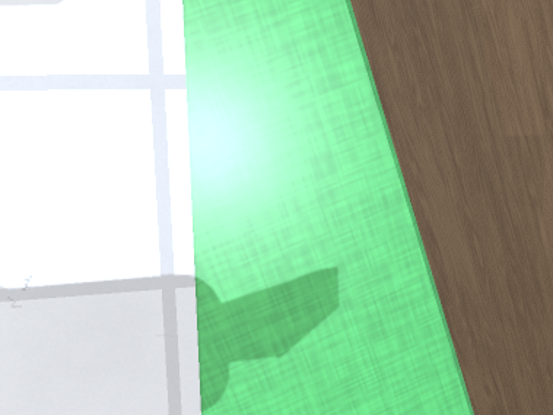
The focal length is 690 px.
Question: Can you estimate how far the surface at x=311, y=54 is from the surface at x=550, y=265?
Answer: 1.176m

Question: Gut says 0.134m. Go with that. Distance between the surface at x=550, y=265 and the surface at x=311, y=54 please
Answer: 1.176m

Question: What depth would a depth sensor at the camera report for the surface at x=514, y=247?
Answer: 1.223m

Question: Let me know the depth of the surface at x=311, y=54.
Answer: 0.193m

